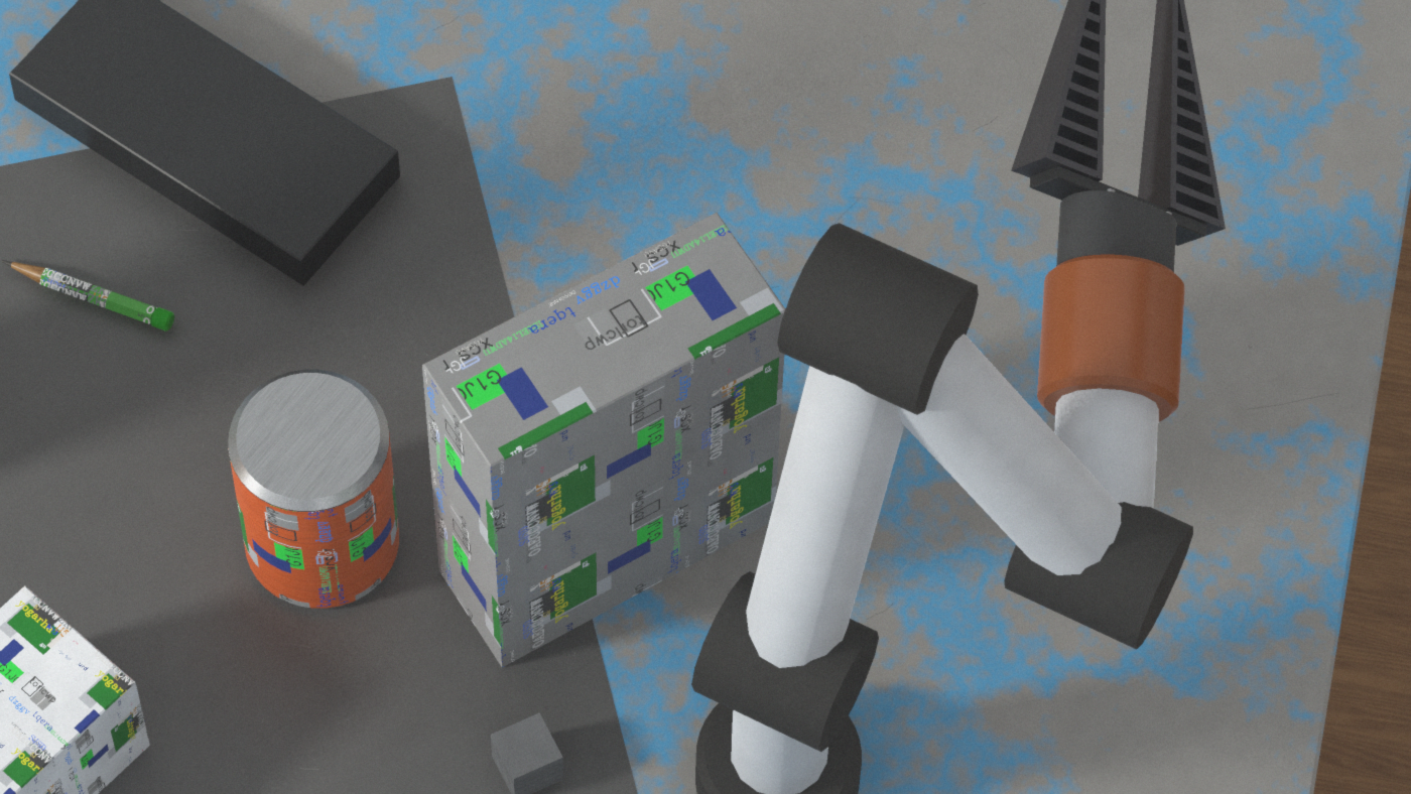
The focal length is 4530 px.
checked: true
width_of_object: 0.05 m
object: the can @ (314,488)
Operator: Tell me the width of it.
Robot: 0.05 m
